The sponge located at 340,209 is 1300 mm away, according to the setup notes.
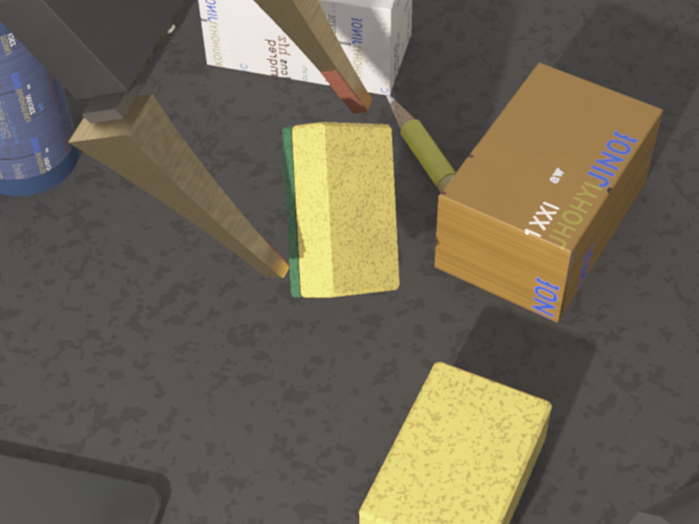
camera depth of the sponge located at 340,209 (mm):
1300
